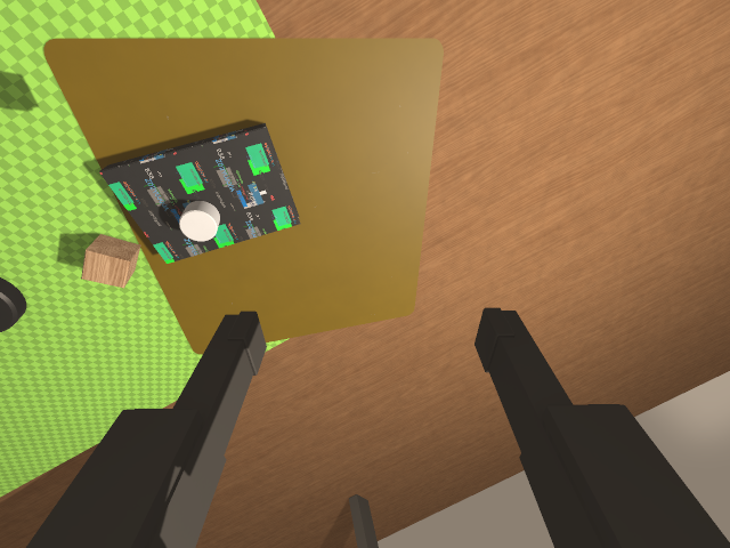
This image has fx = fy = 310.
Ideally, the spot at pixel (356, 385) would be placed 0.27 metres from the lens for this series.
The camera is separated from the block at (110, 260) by 0.349 metres.
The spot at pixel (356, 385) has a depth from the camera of 1.84 metres.
